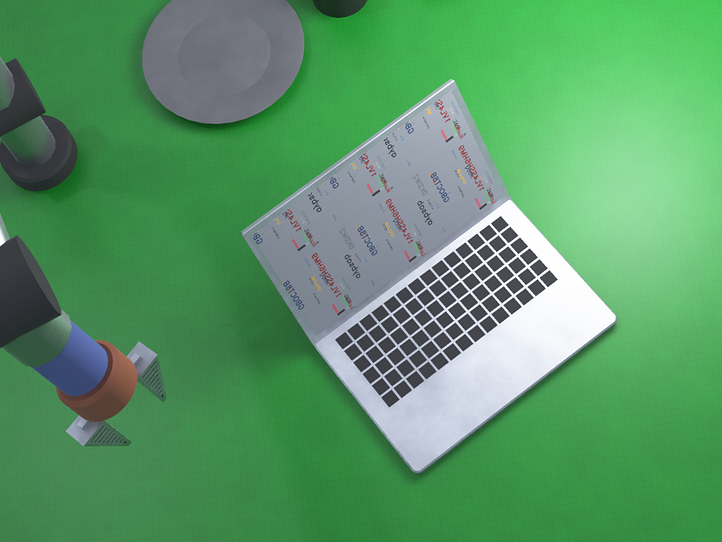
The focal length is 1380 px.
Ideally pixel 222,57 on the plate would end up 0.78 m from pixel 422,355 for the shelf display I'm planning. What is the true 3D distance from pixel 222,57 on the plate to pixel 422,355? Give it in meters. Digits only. 0.52
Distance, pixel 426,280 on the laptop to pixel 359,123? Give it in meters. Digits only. 0.25
